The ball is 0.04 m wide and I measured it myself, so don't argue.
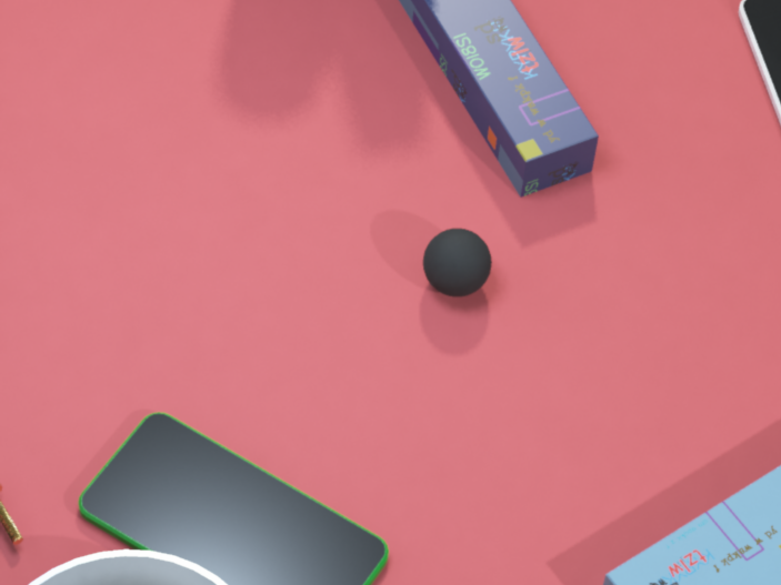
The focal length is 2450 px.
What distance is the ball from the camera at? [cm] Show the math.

Actual span = 4.0 cm (given)
Edge pixels: (433, 286), (481, 238)
Apparent span = √((481 − 433)² + (286 − 238)²) = 68 px
Distance = focal length × actual span / apparent span = 2450 × 4.0 / 68 = 144.1 cm
